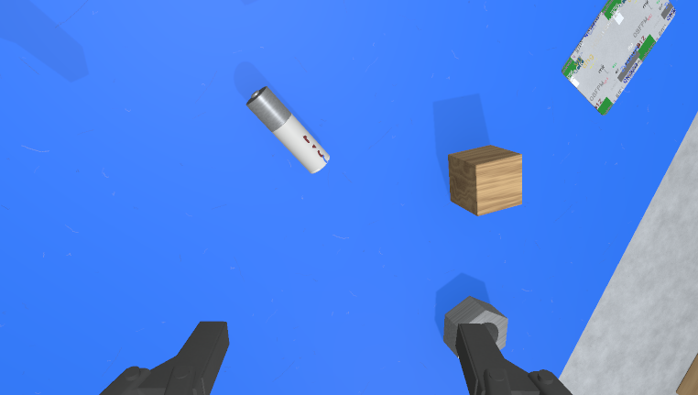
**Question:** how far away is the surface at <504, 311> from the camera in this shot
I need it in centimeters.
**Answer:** 33.1 cm

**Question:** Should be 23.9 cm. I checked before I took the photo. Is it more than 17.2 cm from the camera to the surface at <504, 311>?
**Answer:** yes

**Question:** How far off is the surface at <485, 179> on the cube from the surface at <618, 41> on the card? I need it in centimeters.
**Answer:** 10.4 cm

